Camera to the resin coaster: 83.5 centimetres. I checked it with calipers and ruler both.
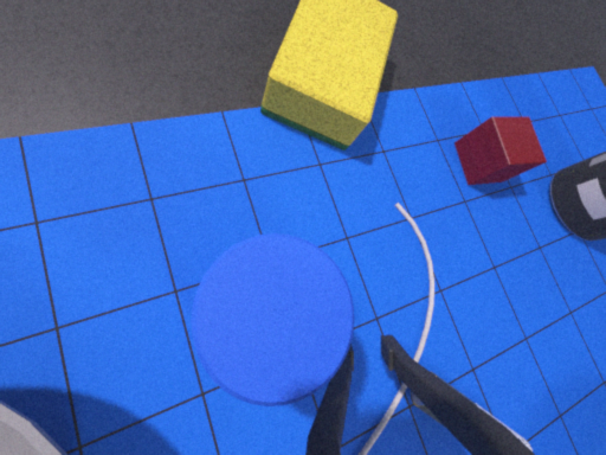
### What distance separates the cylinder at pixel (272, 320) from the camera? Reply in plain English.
The cylinder at pixel (272, 320) sits about 8.7 centimetres away.

